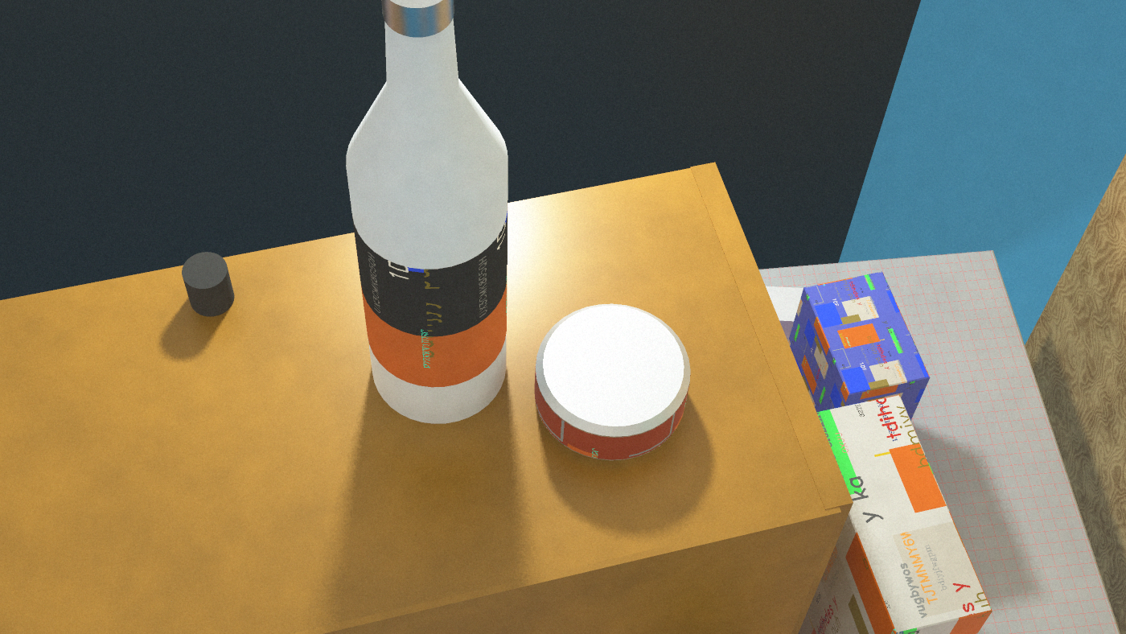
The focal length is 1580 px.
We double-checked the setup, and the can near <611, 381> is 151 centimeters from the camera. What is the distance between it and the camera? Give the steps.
Distance from the camera = 151.0 cm, as given
So the depth is 151.0 cm.
